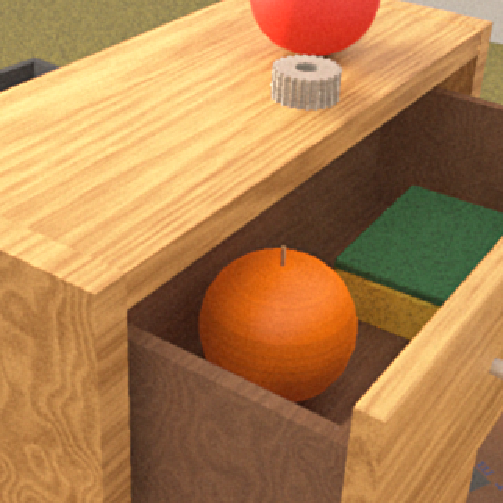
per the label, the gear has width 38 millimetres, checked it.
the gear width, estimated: 38 millimetres.
